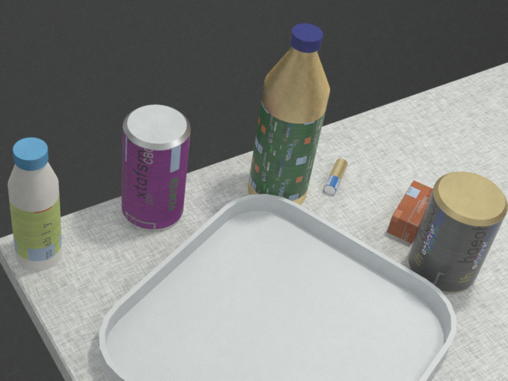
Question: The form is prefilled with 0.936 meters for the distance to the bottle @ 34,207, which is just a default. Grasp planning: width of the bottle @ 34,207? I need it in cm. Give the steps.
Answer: Depth ≈ 81.2 cm
Endpoints: (10, 205), (59, 202)
Size in pixels = √((59 - 10)² + (205 - 202)²) = 49 px
Focal length ≈ 870 px
Real size = depth · size in pixels / focal length = 81.2 · 49 / 870 = 4.6 cm
